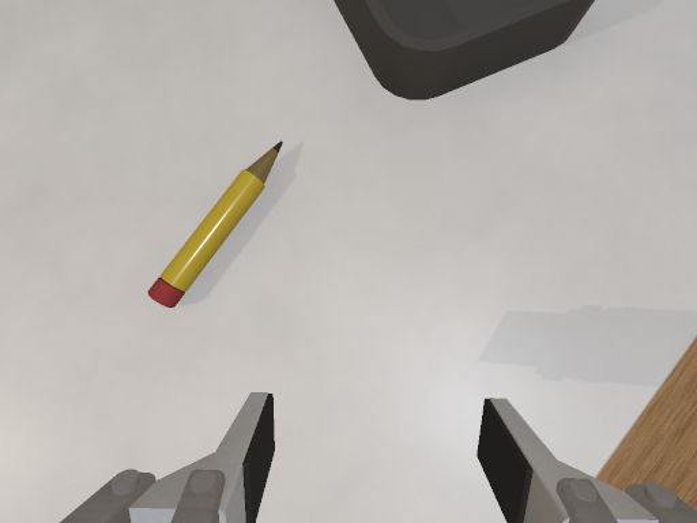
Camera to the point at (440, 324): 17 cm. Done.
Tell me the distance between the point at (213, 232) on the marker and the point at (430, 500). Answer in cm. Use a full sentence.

The vector from the point at (213, 232) on the marker to the point at (430, 500) has a length of 15.7 cm.

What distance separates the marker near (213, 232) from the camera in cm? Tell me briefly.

The depth of the marker near (213, 232) is 16.9 cm.

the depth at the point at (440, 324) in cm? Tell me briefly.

The depth of the point at (440, 324) is 17 cm.

